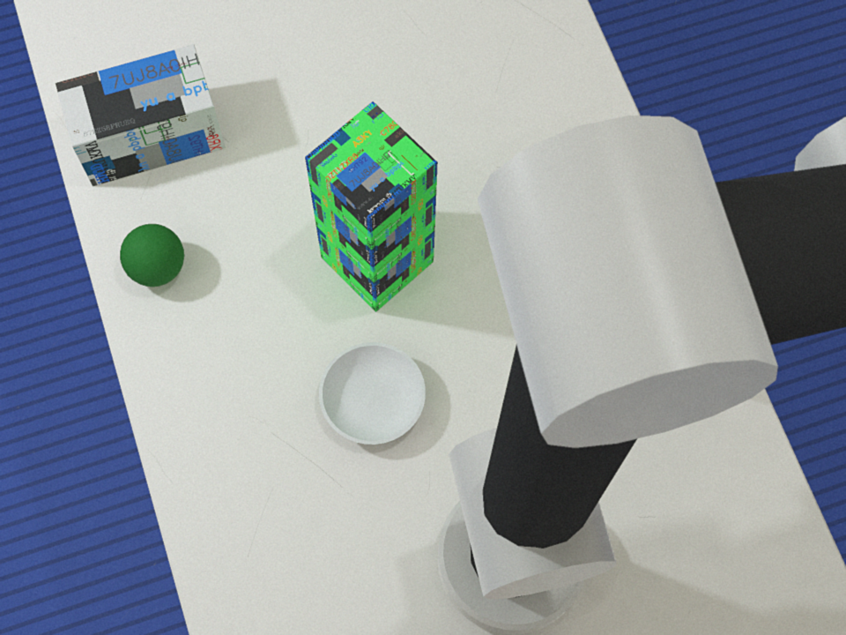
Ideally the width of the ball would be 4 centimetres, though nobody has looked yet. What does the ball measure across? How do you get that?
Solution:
Depth ~ 112.6 cm
Endpoints: (120, 255), (183, 255)
Size in pixels = 183 - 120 = 63 px
Focal length ~ 1310 px
Real size = depth * size in pixels / focal length = 112.6 * 63 / 1310 = 5.4 cm
